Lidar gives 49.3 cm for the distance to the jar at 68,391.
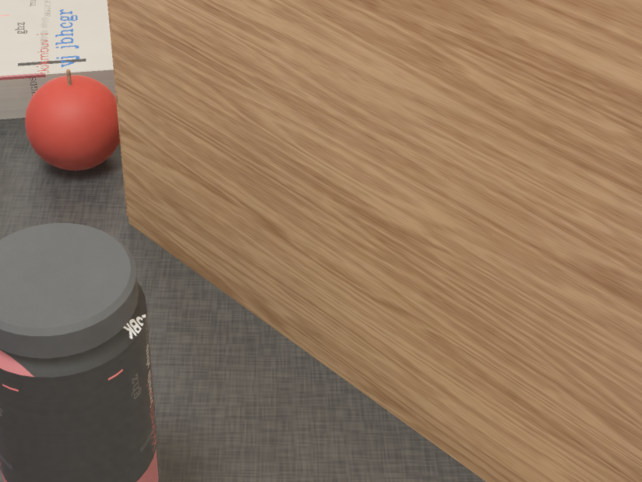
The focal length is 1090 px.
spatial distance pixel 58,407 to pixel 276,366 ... 23.6 cm
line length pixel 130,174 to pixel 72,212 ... 7.3 cm
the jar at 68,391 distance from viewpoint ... 49.3 cm
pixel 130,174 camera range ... 78.5 cm
